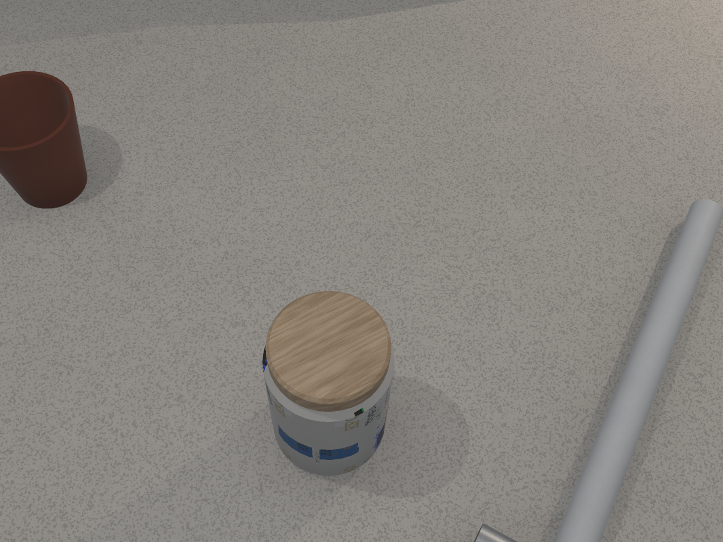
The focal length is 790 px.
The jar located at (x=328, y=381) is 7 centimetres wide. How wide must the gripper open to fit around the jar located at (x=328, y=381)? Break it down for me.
Actual size = 7.0 cm, as given
Answer: 7.0 cm
